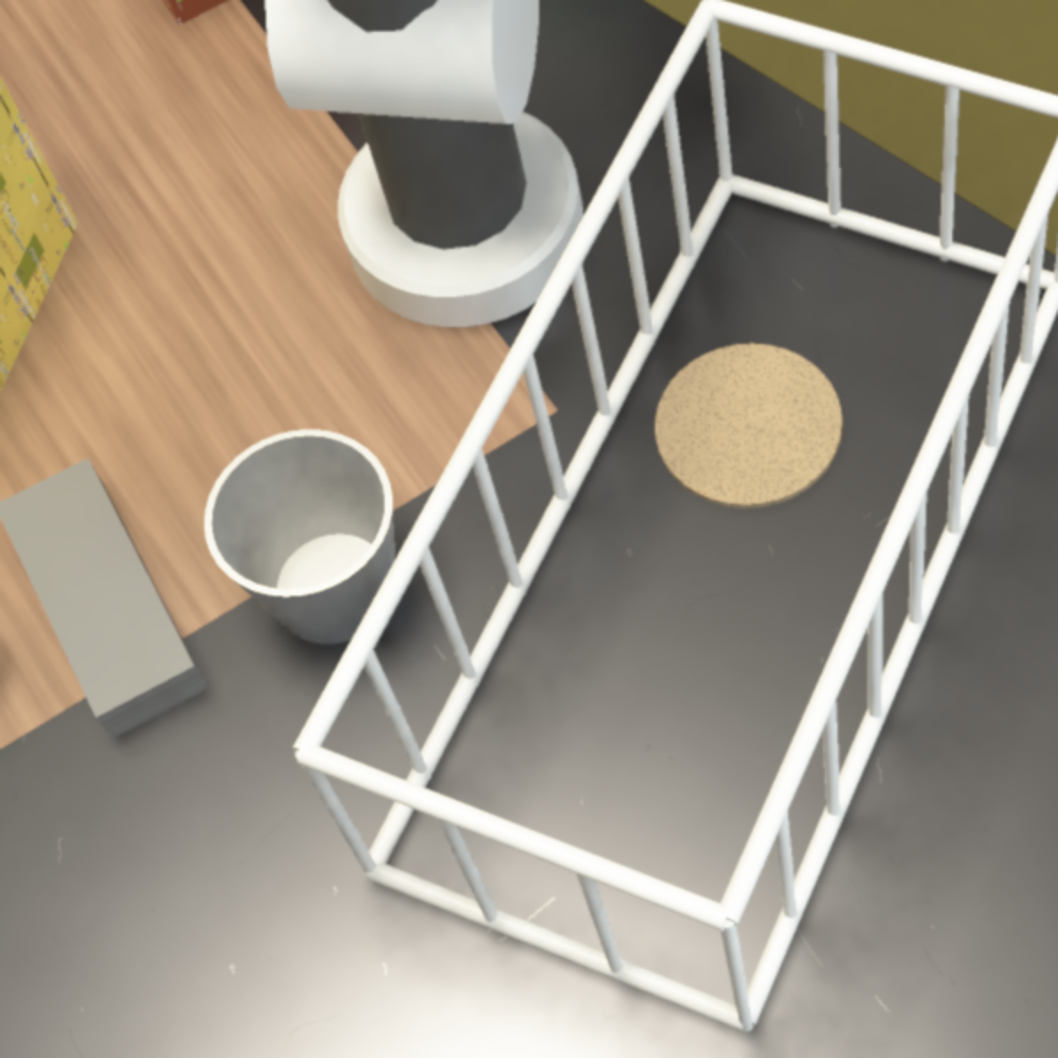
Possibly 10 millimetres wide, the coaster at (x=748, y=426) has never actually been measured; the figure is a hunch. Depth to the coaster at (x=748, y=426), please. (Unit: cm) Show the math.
Actual span ≈ 9.0 cm
Endpoints: (656, 426), (841, 426)
Span in pixels = 841 - 656 = 185 px
Focal length ≈ 2240 px
Depth = focal length × actual span / span in pixels = 2240 × 9.0 / 185 = 109.0 cm
